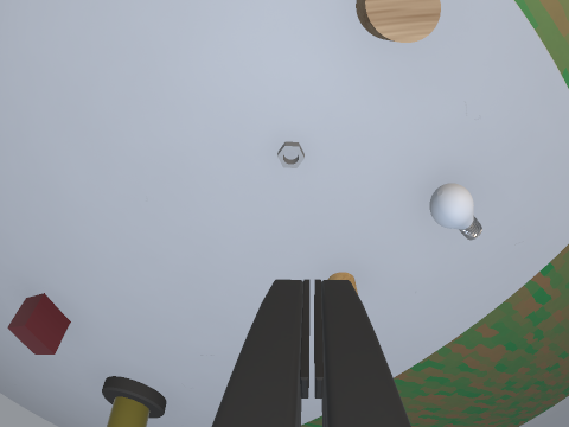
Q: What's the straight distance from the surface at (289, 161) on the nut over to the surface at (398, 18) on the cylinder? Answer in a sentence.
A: I'd say 9.4 cm.
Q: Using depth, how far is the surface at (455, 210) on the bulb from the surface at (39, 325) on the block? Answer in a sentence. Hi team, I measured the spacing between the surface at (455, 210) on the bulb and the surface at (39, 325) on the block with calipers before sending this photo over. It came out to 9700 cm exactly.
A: It looks closer to 36.2 cm, so I'd double-check that 9700 cm.
